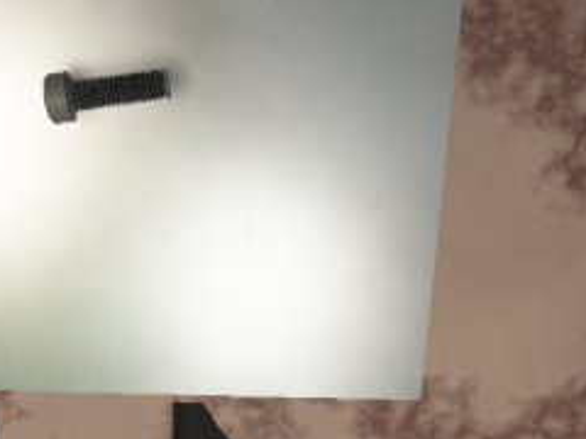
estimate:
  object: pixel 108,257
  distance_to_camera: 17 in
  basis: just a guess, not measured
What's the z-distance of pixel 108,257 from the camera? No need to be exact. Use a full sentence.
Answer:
The z-distance from the camera to pixel 108,257 is 14 in.
